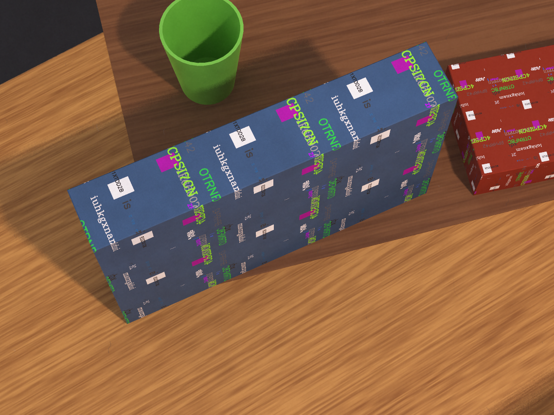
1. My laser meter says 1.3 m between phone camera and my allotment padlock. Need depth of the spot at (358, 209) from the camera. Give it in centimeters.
103
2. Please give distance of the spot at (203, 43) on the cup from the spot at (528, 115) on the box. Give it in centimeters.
32
